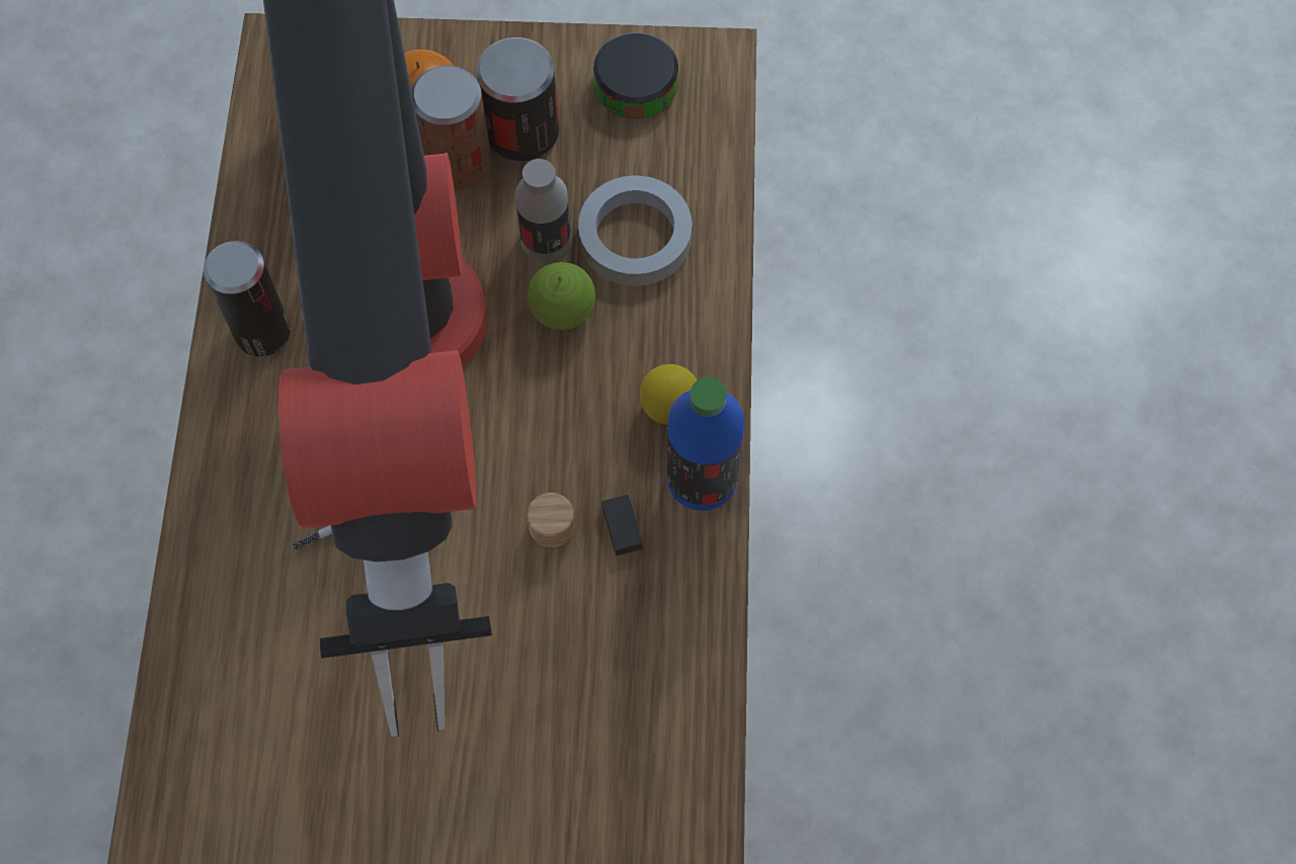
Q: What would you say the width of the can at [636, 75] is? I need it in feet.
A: About 0.3 feet.
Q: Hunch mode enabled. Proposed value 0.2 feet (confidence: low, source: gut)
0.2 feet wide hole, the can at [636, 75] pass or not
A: No.
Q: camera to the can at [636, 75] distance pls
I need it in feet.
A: About 5.6 feet.
